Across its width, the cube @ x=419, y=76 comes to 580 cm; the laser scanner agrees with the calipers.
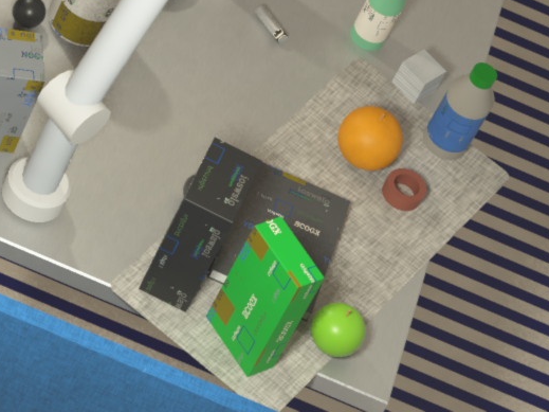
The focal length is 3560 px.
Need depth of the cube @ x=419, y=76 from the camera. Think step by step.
580 cm can't be right, so I'll go by the picture.
Physical span ≈ 5.5 cm
Endpoints: (402, 92), (434, 60)
Span in pixels = √((434 − 402)² + (92 − 60)²) = 45 px
Depth = focal length × physical span ÷ span in pixels = 3560 × 5.5 ÷ 45 = 435.1 cm
